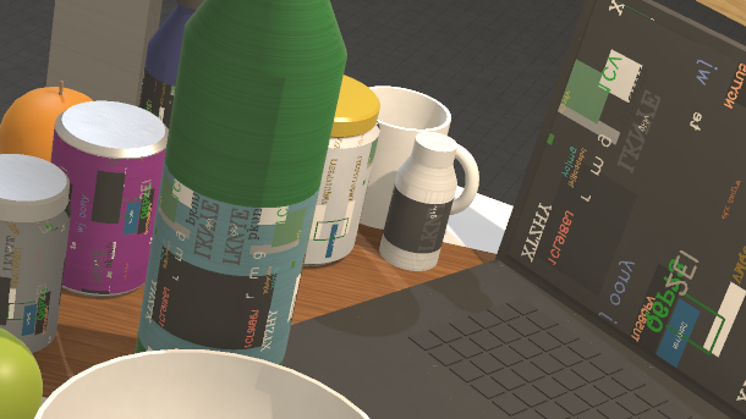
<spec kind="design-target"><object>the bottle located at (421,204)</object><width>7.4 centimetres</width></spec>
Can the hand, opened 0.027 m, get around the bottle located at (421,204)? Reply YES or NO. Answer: NO.
